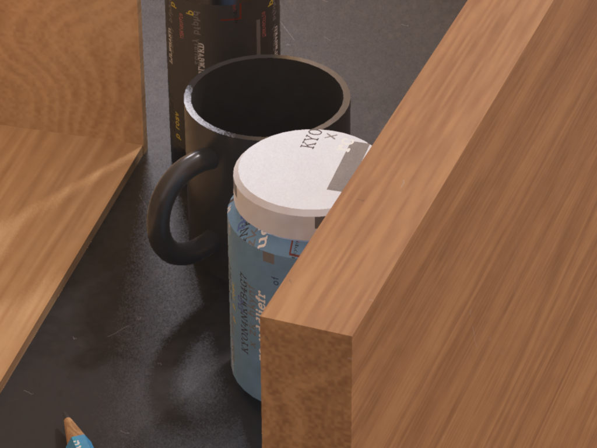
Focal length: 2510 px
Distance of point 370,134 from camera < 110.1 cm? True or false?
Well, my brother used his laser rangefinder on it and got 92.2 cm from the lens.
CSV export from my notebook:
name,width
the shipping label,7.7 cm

True

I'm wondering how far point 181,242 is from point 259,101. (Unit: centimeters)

6.4 cm

